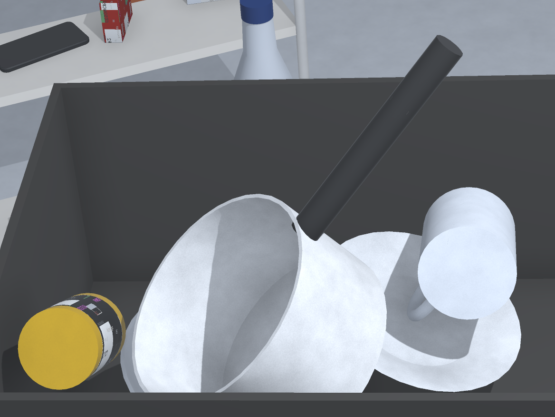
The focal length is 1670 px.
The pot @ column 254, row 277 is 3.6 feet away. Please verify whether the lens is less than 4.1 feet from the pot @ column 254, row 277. yes
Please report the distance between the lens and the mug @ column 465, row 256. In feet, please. 3.6 feet.
